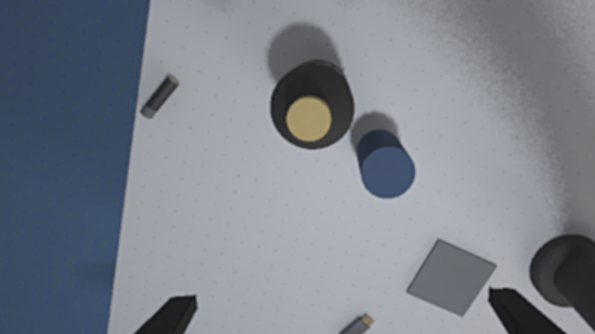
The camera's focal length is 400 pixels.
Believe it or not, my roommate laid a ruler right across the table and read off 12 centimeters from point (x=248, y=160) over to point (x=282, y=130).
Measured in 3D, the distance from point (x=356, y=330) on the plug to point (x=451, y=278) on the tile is 11.3 centimeters.
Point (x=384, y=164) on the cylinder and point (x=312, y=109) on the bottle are 10.1 centimeters apart.
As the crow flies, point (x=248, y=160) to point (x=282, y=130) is 12 centimeters.
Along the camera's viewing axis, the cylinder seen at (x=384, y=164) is 30.3 centimeters out.
